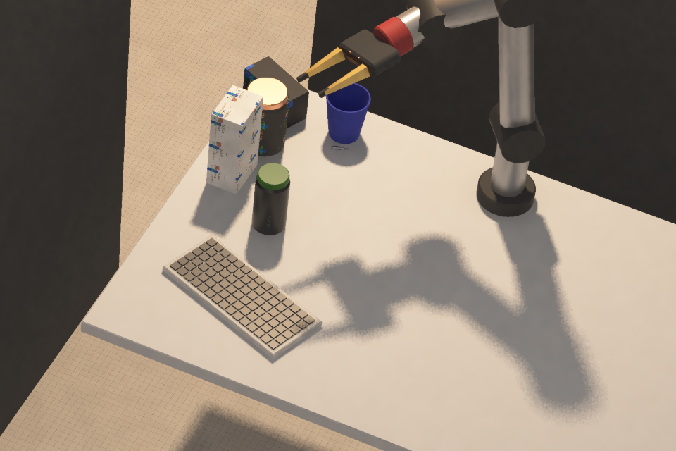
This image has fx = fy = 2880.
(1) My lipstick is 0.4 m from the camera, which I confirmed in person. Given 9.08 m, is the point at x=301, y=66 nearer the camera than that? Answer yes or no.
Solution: Yes.
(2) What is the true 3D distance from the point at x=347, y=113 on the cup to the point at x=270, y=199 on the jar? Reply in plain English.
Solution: Taking depth into account, the point at x=347, y=113 on the cup and the point at x=270, y=199 on the jar are 0.3 m apart.
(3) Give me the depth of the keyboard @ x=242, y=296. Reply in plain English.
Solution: The keyboard @ x=242, y=296 is at a depth of 5.45 m.
